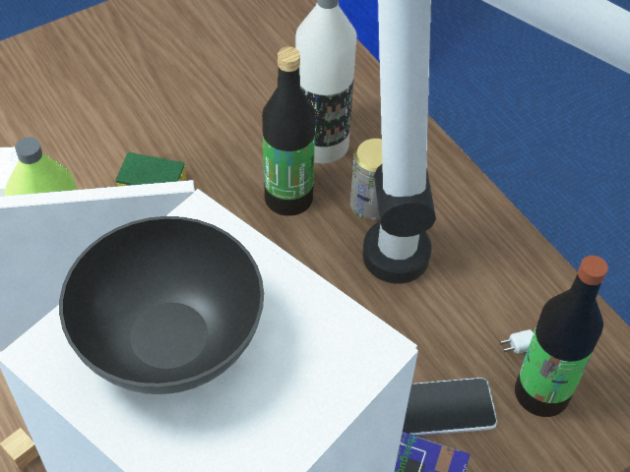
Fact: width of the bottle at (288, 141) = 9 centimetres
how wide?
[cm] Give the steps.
Physical size = 9.0 cm (as stated)
So the width is 9.0 cm.
